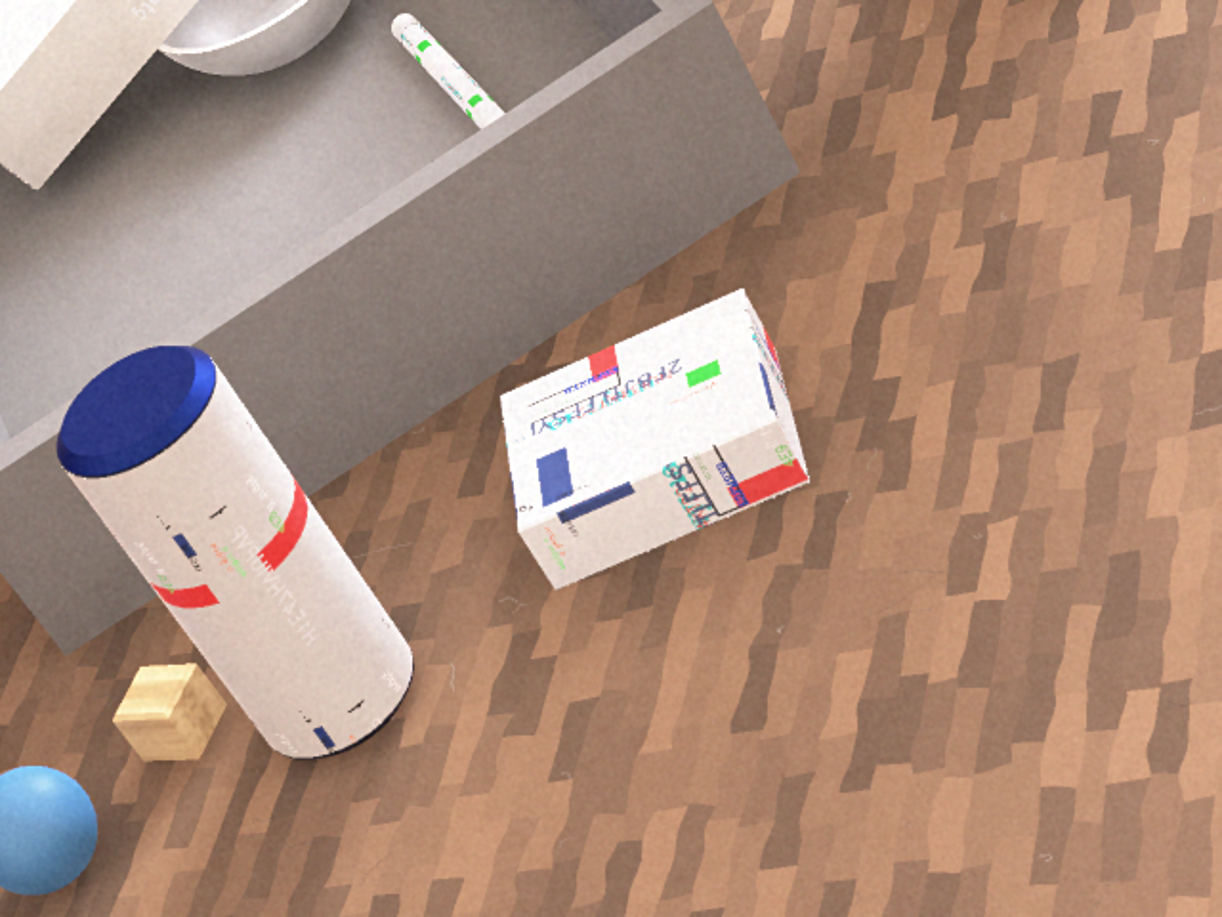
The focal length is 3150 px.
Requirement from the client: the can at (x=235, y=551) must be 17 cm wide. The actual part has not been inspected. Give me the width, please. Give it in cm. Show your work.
Depth ≈ 93.0 cm
Edges: (164, 604), (310, 502)
Span in the image = √((310 - 164)² + (604 - 502)²) = 178 px
Actual span = depth × span in the image / focal length = 93.0 × 178 / 3150 = 5.3 cm
